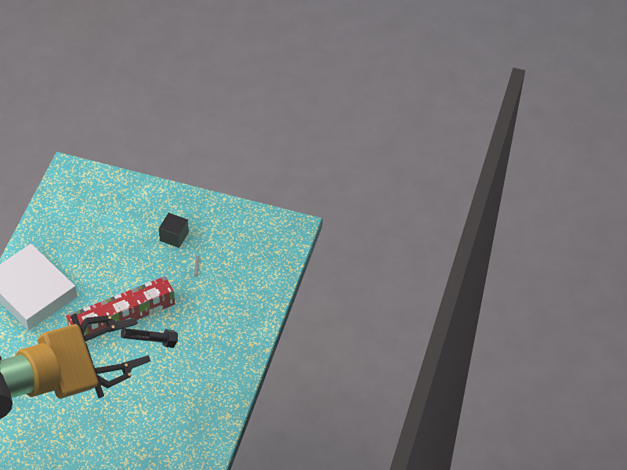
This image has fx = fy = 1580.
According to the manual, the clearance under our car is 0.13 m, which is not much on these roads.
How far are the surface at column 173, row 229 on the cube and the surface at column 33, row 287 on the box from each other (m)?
The vector from the surface at column 173, row 229 on the cube to the surface at column 33, row 287 on the box has a length of 0.27 m.
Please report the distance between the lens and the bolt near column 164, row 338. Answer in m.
In camera coordinates, the bolt near column 164, row 338 has a depth of 2.4 m.
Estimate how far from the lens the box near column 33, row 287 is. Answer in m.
The camera sees the box near column 33, row 287 at a depth of 2.76 m.
